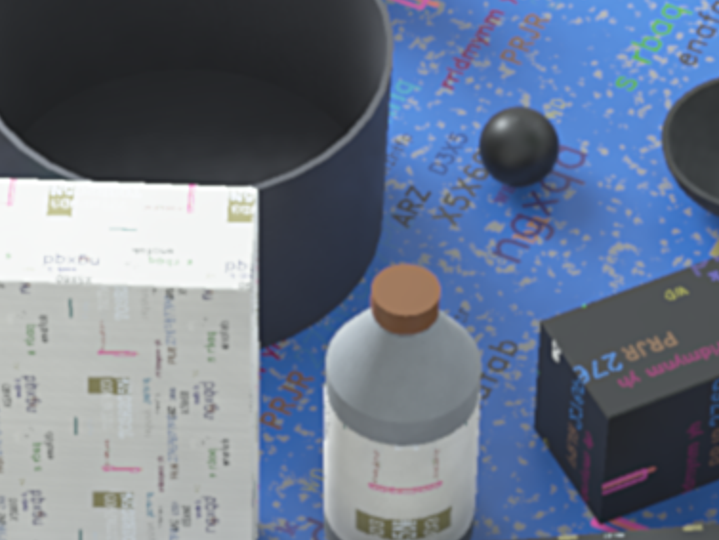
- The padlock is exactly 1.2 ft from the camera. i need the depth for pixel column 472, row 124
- 7.9 ft.
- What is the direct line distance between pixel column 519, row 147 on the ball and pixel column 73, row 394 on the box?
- 1.2 ft.
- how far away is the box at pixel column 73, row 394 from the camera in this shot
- 6.9 ft.
